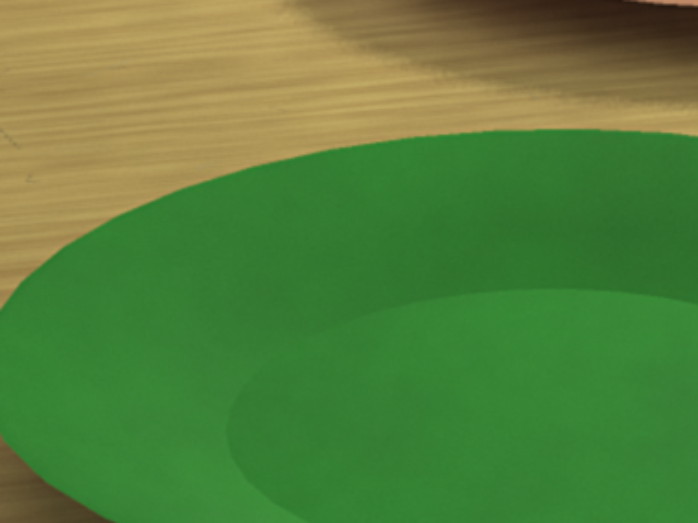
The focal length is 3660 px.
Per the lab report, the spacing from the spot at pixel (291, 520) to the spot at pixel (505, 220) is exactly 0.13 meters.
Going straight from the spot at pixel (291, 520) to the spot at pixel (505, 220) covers 0.13 meters.
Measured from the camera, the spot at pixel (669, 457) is 0.68 meters away.
